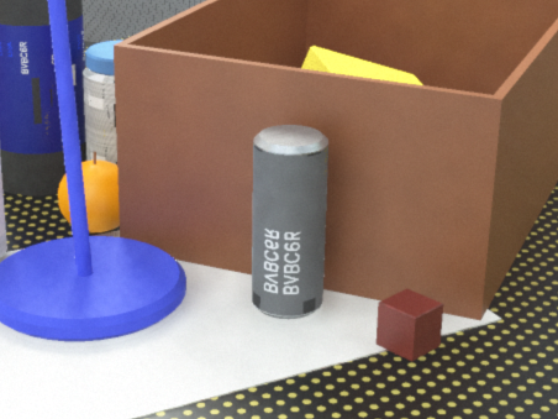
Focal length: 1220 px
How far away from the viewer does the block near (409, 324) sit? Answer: 827 millimeters
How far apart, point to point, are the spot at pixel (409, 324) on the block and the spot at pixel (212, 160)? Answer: 209 millimeters
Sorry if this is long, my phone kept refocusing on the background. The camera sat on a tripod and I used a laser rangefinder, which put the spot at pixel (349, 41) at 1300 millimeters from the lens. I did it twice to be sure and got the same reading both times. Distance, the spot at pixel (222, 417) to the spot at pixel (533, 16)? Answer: 613 millimeters
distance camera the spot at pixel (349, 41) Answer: 1300 millimeters
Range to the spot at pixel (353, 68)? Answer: 1085 millimeters
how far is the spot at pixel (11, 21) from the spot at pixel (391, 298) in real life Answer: 428 millimeters
